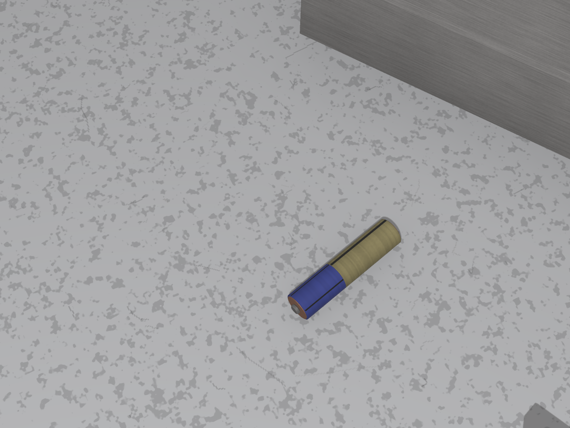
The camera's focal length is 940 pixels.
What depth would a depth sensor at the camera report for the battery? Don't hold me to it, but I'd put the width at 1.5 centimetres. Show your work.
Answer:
Real size ≈ 1.0 cm
Opposite edges: (334, 257), (353, 280)
Size in the image = √((353 - 334)² + (280 - 257)²) = 30 px
Depth = focal length · real size / size in the image = 940 · 1.0 / 30 = 31.3 cm
